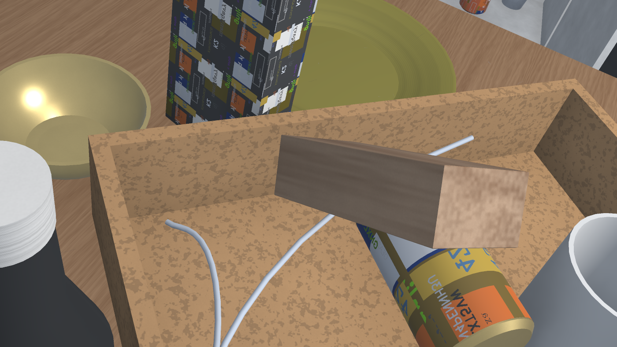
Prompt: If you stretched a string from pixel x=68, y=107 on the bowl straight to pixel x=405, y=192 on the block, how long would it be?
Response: ~30 cm

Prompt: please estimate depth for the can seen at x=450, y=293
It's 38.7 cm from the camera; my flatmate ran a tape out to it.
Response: 38.7 cm

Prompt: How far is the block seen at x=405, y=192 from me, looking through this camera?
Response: ~31.4 cm

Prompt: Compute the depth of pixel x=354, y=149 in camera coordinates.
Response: ~34.7 cm

